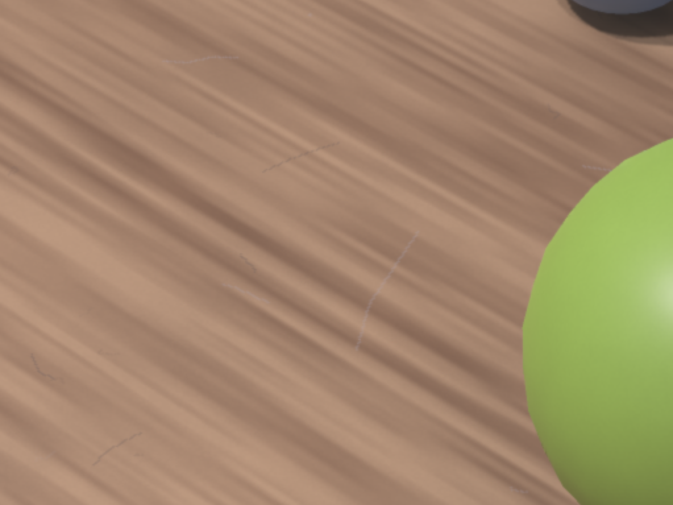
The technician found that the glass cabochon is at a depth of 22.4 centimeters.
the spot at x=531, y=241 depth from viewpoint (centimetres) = 64.7
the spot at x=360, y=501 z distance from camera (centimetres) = 59.7
